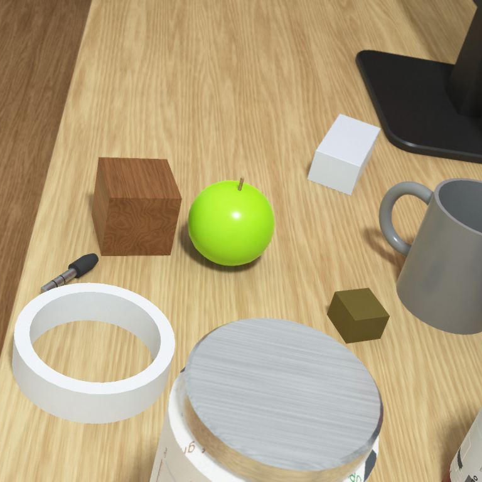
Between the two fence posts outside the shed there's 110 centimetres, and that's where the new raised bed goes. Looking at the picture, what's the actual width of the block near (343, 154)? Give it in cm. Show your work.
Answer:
Distance from the camera ≈ 72.1 cm
Opposite edges: (320, 144), (367, 162)
Apparent size = √((367 − 320)² + (162 − 144)²) = 50 px
Focal length ≈ 840 px
Real size = distance from the camera × apparent size ÷ focal length = 72.1 × 50 ÷ 840 = 4.3 cm
